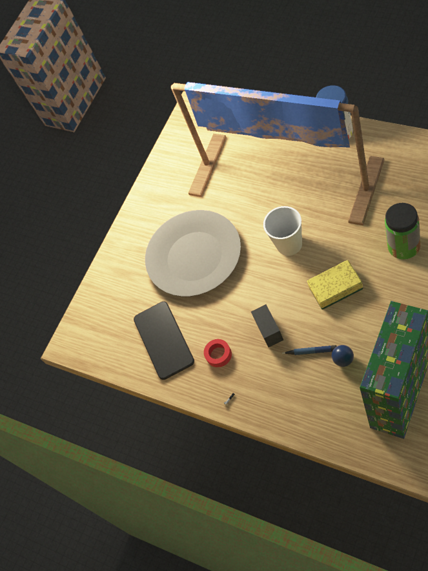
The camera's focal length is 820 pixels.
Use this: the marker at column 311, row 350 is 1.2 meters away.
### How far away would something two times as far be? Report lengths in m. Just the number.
2.4

